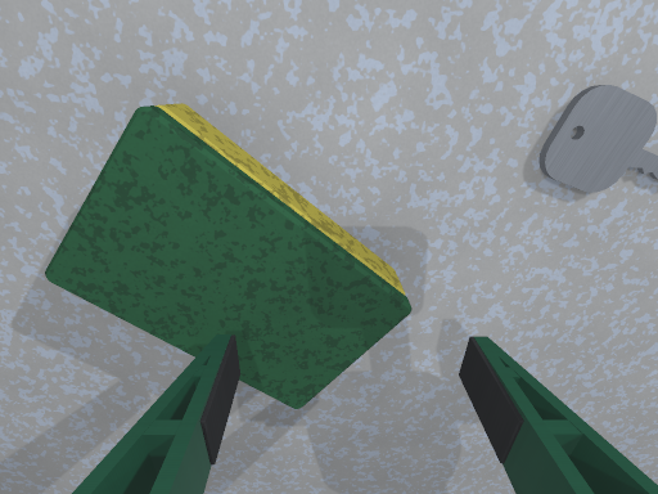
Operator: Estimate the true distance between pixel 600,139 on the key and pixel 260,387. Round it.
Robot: Approx. 13cm
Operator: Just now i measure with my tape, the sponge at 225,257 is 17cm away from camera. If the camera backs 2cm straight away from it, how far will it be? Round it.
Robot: 19cm
